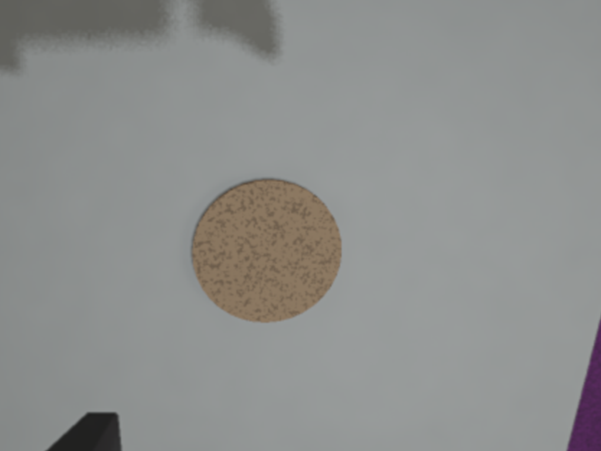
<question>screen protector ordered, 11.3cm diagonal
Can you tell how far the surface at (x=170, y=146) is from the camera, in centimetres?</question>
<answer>around 35 centimeters</answer>
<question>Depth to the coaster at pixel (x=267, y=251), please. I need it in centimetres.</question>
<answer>around 37.1 centimeters</answer>
